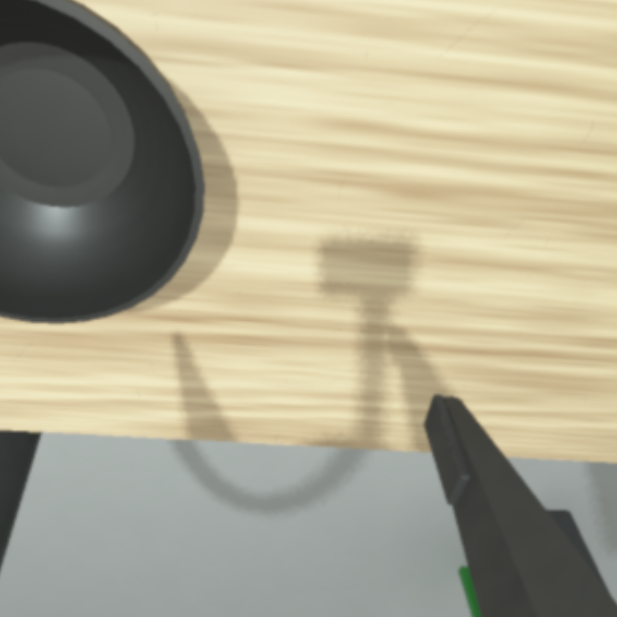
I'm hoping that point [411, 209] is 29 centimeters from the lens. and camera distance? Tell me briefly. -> 24.6 centimeters.
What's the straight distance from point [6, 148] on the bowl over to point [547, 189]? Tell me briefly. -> My estimate is 21.8 centimeters.
